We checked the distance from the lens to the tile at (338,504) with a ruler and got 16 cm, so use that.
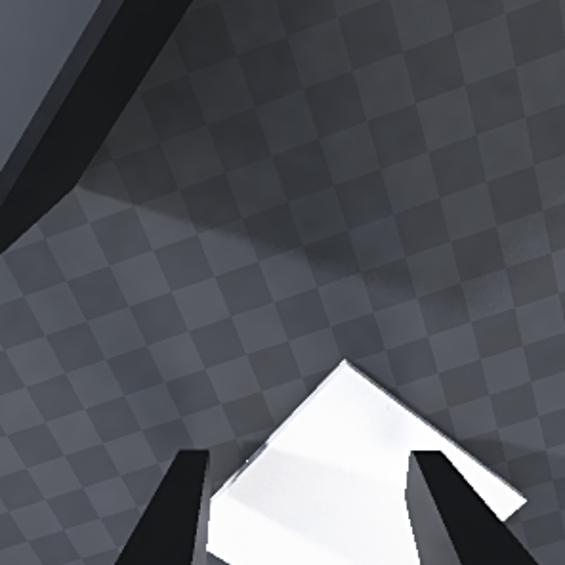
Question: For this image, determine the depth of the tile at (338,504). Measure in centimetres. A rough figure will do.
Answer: 16 cm

